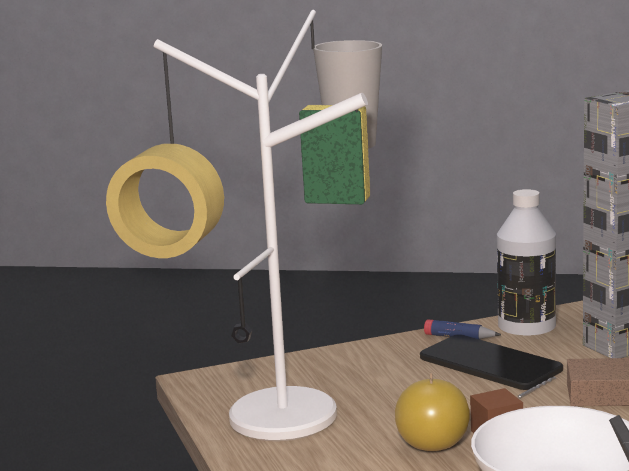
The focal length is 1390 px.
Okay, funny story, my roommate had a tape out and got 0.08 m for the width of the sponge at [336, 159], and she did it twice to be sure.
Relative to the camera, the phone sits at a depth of 1.92 m.
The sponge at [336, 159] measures 0.08 m across.
